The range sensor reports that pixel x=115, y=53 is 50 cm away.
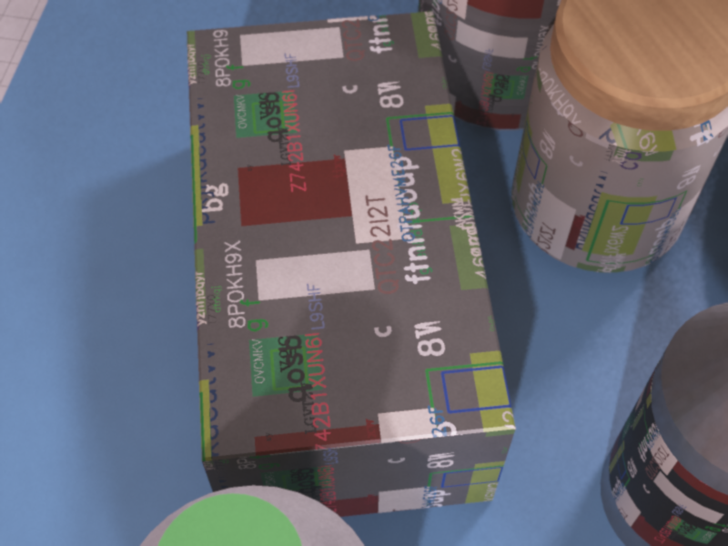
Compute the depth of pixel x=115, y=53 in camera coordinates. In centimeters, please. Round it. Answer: 50 cm.
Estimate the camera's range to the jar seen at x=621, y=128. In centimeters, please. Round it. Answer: 36 cm.
